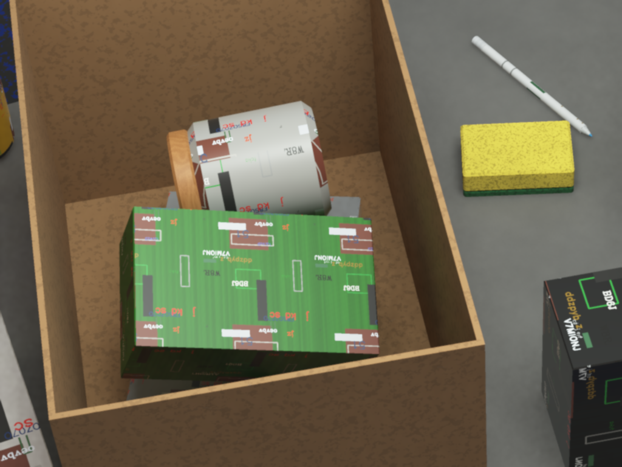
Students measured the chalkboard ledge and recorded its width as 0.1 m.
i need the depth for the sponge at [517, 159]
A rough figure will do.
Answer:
1.6 m
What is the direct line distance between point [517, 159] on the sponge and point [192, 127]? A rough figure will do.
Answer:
0.3 m
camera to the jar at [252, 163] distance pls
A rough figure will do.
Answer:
1.4 m
